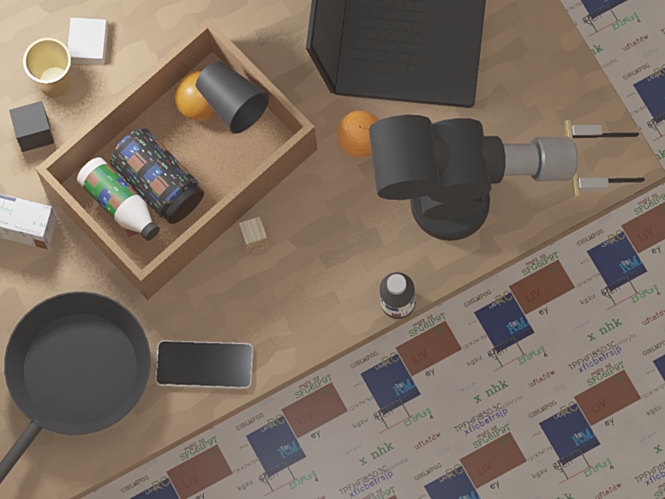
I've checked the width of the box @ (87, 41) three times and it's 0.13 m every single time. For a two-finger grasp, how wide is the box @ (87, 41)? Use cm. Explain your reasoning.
Real span = 13.0 cm (your figure)
Answer: 13.0 cm
